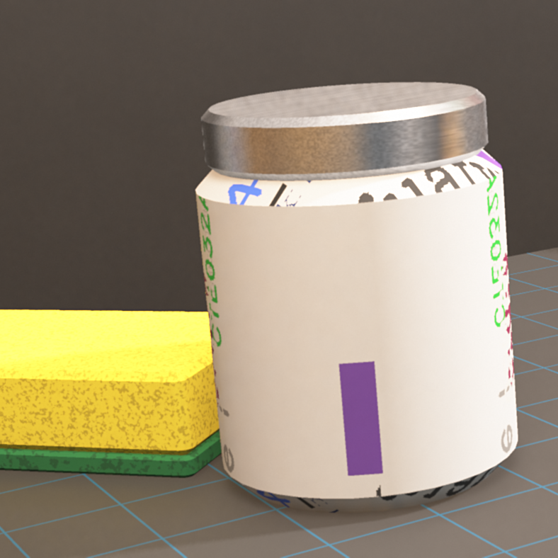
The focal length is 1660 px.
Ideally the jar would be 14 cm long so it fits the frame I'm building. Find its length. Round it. 11 cm
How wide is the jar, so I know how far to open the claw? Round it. 8 cm
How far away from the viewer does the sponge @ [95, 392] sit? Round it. 44 cm
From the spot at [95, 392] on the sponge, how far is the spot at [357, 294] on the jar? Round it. 9 cm
